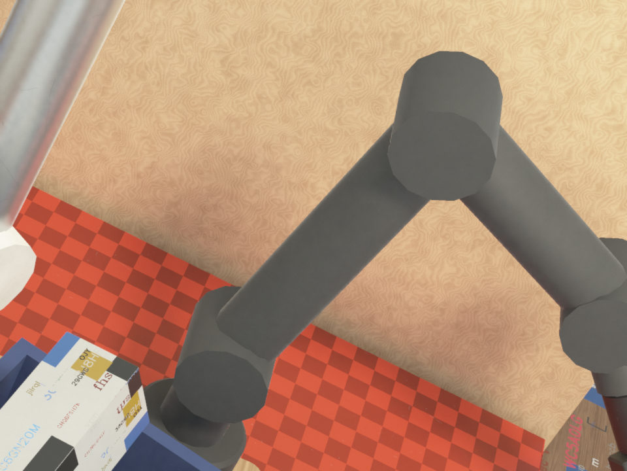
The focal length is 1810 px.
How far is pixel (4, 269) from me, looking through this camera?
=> 4.8 ft
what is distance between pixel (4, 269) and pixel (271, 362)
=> 0.8 ft
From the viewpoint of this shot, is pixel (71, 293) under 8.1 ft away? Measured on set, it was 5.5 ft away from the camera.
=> yes
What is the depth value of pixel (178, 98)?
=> 5.5 ft
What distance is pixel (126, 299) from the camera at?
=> 5.6 ft
